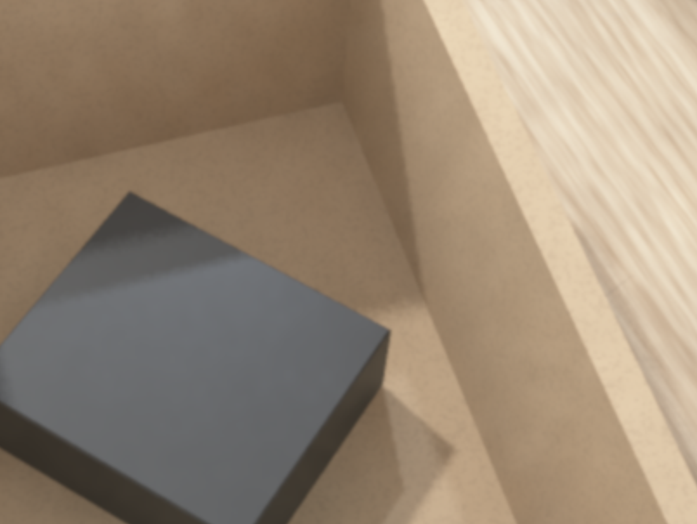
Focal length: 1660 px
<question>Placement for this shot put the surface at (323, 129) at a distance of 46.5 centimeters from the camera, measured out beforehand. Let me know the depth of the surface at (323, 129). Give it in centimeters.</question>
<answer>Depth: 46.5 centimeters.</answer>
